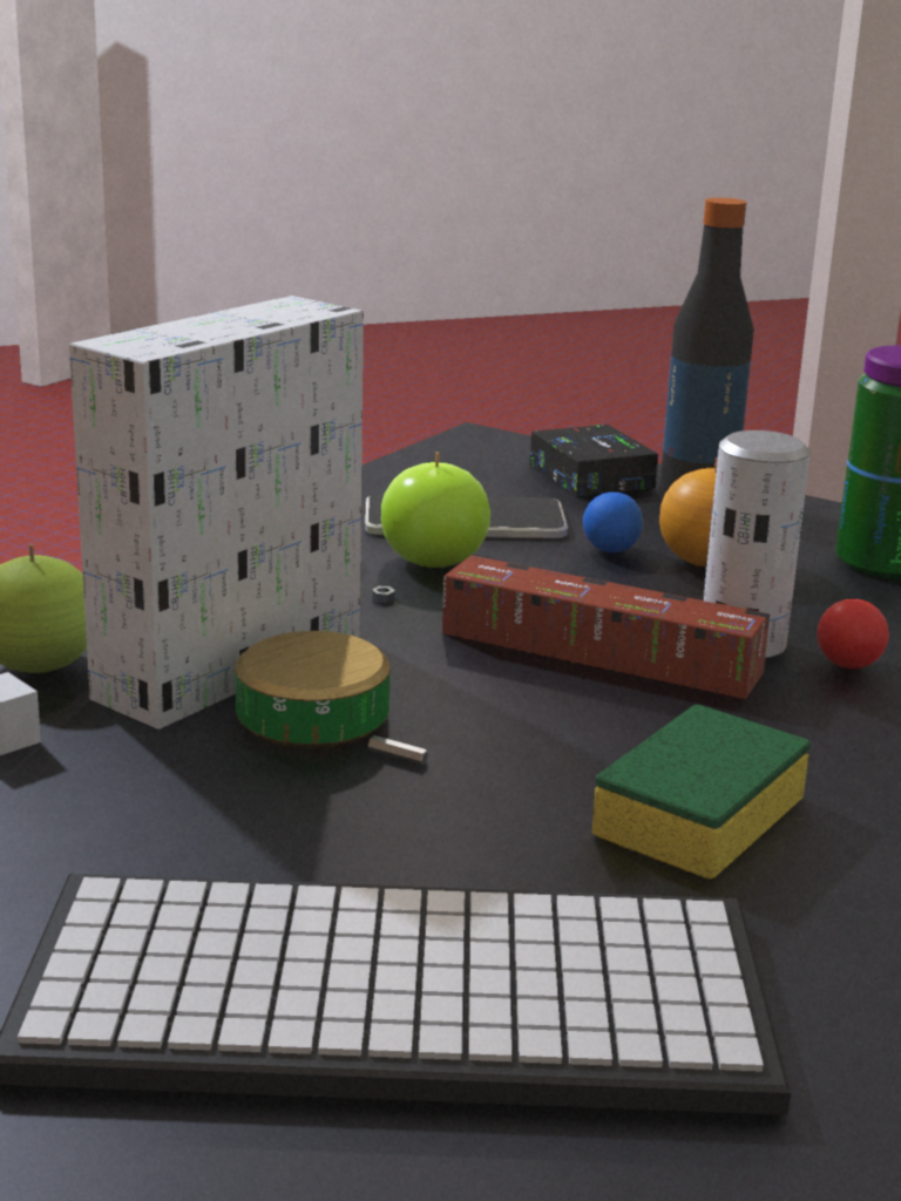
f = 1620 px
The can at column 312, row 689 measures 82 millimeters across.
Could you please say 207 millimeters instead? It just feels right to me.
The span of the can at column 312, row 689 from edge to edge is 82 millimeters.
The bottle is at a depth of 1196 millimeters.
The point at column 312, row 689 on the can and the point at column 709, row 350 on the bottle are 487 millimeters apart.
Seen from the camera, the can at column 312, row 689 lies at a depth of 858 millimeters.
